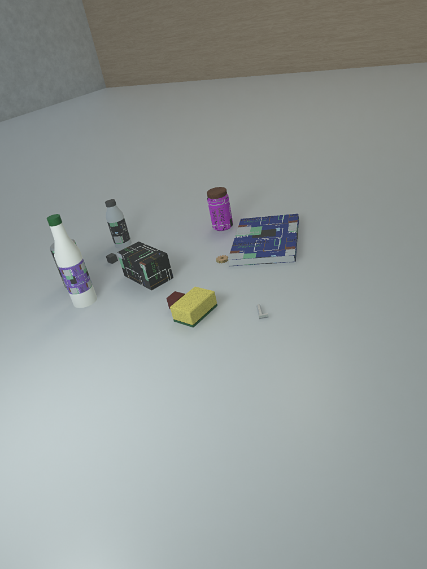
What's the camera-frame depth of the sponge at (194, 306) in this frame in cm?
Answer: 99.9 centimetres
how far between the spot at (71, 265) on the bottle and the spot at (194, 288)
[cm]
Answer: 29.5 centimetres
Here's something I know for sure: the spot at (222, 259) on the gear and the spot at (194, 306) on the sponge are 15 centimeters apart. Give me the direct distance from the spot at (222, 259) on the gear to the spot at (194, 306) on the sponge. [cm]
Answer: 15 centimetres
